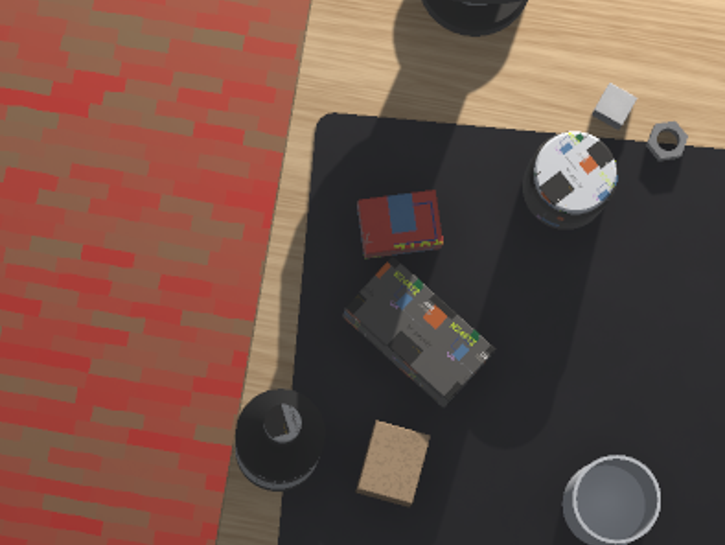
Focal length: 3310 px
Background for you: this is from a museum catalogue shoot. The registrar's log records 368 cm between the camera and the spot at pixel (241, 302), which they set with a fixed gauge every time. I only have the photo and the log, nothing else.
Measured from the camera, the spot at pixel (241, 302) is 368 cm away.
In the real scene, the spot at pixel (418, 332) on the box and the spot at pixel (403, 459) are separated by 11 cm, point to point.
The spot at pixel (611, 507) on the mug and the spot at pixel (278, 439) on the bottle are 43 cm apart.
